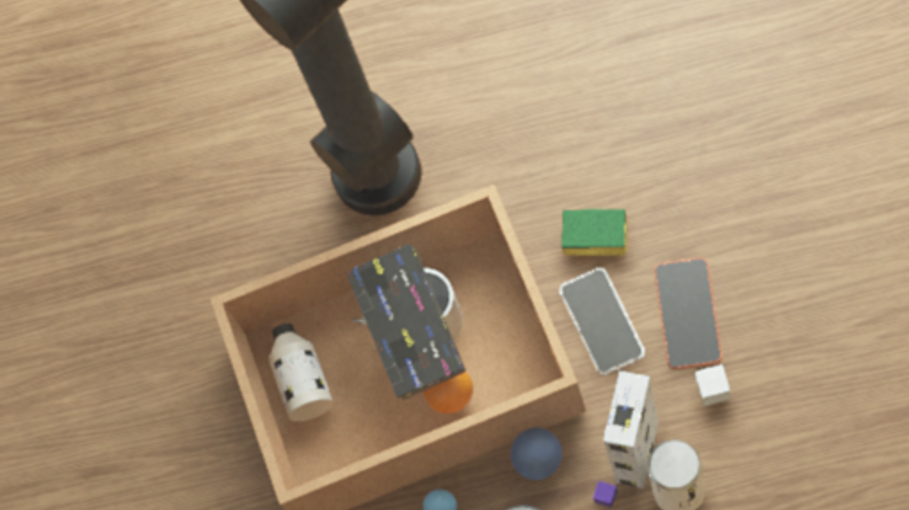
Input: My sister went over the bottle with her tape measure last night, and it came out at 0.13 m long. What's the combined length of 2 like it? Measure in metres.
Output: 0.26 m
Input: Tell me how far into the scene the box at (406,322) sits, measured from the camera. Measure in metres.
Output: 2.42 m
